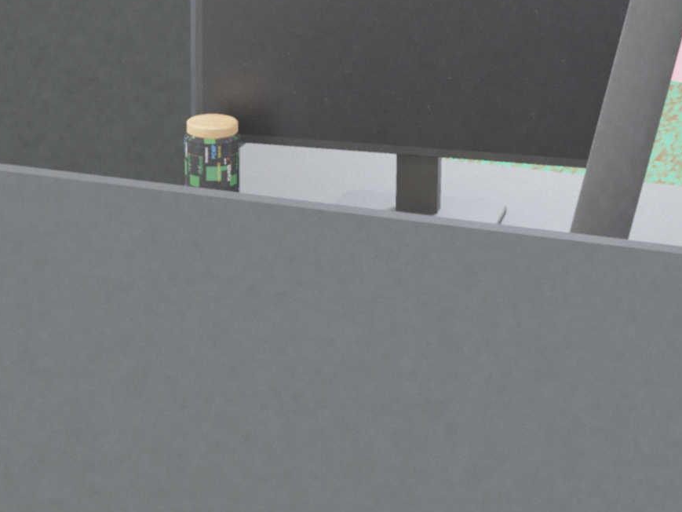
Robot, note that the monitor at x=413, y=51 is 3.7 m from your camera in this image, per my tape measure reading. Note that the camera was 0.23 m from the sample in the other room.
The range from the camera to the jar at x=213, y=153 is 3.69 m.
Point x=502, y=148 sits 3.72 m from the camera.
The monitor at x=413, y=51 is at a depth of 3.7 m.
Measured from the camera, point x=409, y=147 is 3.74 m away.
